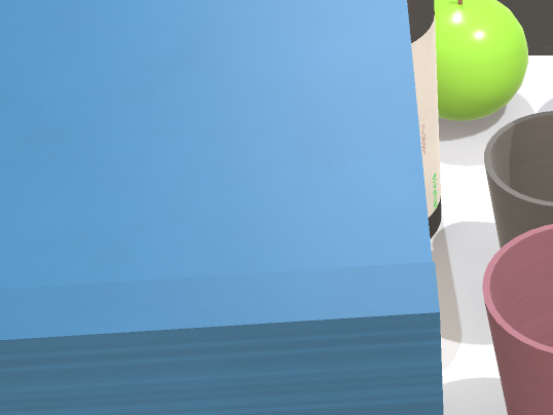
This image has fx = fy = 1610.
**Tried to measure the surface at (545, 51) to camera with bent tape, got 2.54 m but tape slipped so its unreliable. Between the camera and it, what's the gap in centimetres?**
213.3 cm

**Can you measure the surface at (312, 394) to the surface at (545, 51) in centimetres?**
184.5 cm

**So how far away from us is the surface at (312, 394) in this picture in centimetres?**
33.8 cm

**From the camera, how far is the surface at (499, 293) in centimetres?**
67.4 cm

